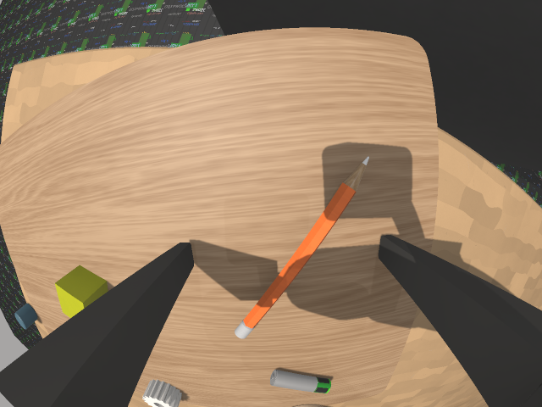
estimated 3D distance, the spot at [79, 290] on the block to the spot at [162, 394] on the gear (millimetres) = 136
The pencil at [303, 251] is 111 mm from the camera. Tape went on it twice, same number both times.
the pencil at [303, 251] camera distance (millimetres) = 111
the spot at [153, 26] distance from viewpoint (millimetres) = 849
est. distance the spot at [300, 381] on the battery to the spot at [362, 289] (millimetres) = 93
